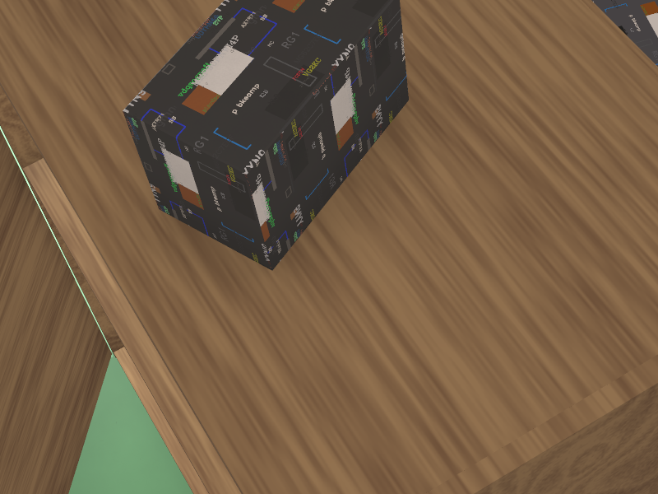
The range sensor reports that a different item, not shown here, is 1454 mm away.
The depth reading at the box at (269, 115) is 573 mm.
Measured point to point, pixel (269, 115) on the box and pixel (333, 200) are 79 mm apart.
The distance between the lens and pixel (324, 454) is 568 mm.
